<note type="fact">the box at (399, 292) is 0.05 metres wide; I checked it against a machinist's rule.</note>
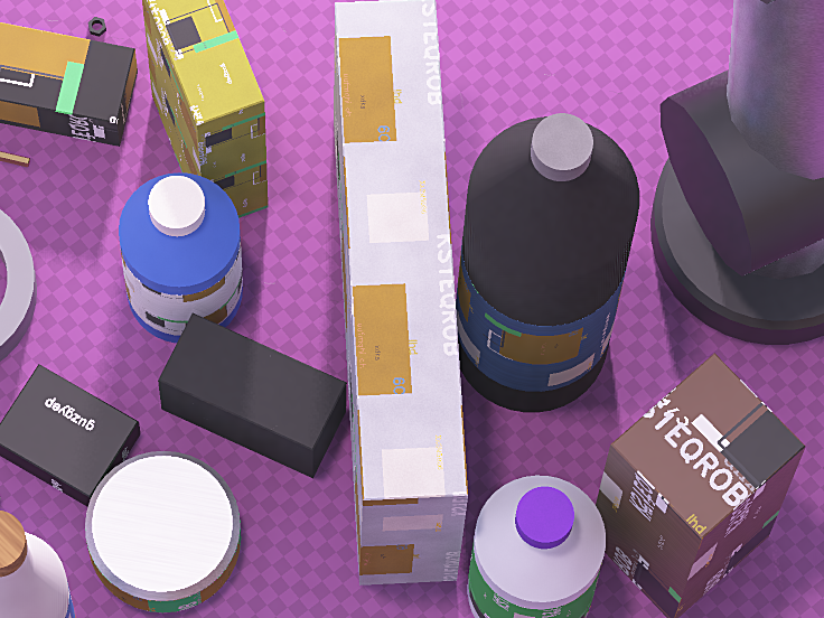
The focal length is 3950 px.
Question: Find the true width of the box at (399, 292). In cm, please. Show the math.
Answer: Physical size = 5.0 cm (as stated)
No estimate is needed, so the answer is 5.0 cm.
